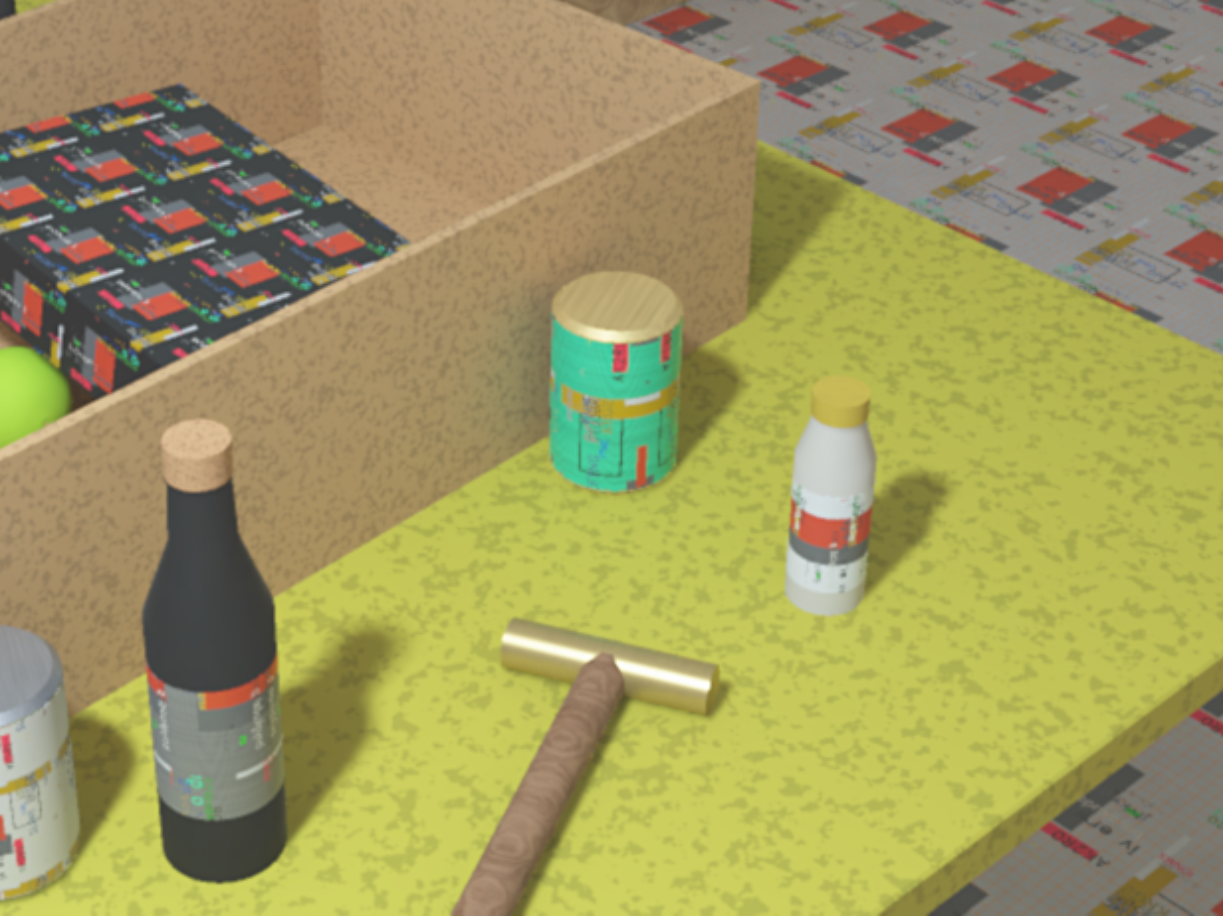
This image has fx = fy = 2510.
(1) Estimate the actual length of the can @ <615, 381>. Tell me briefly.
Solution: The longest visible dimension of the can @ <615, 381> is 13cm.
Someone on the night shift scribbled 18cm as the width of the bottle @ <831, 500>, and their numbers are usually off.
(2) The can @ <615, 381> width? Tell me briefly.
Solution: For the can @ <615, 381>, the width is 7cm.
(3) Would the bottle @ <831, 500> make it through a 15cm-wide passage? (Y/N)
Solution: Y.
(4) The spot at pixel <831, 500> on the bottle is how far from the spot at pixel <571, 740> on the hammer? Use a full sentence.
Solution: The Euclidean distance from the spot at pixel <571, 740> on the hammer to the spot at pixel <831, 500> on the bottle measures 20cm.
